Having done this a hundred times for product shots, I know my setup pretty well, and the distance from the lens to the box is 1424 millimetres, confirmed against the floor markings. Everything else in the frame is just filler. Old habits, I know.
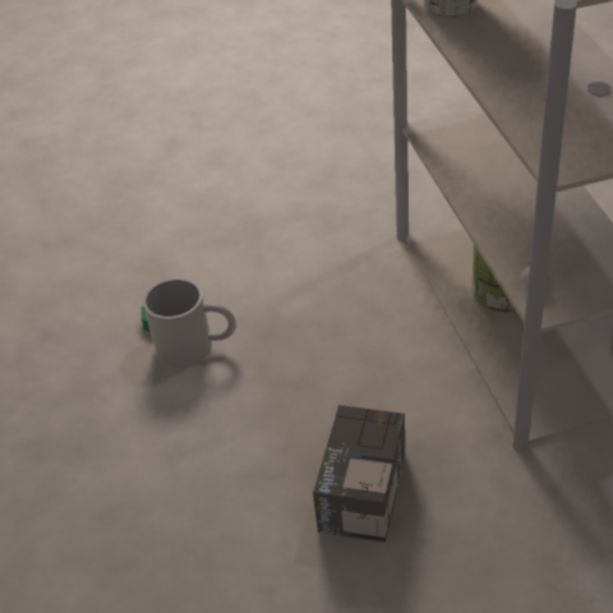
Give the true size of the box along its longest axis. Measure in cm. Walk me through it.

Distance ≈ 142.4 cm (from the question)
Opposite edges: (345, 535), (373, 411)
Size in pixels = √((373 − 345)² + (535 − 411)²) = 127 px
Focal length ≈ 1060 px
True size = distance × size in pixels / focal length = 142.4 × 127 / 1060 = 17.1 cm
